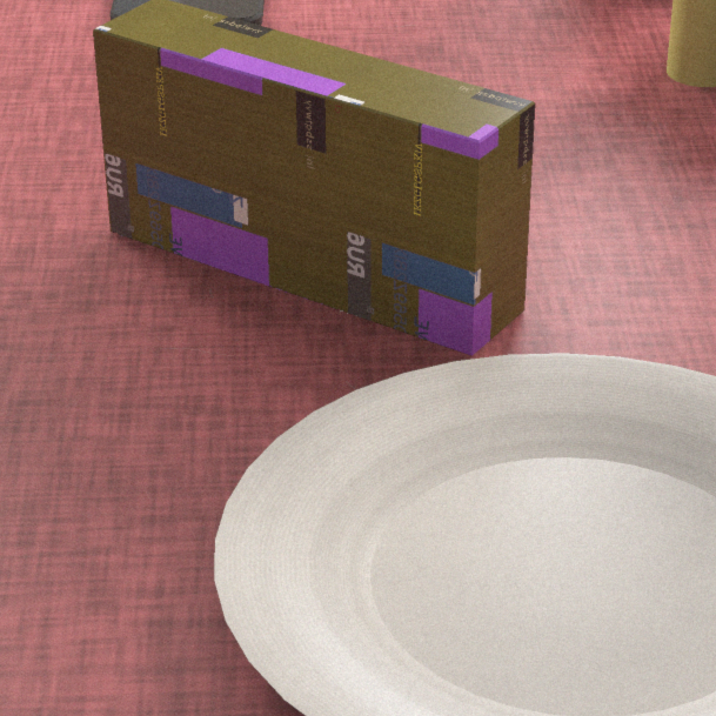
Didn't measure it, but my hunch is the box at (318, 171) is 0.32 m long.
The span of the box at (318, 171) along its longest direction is 0.185 m.
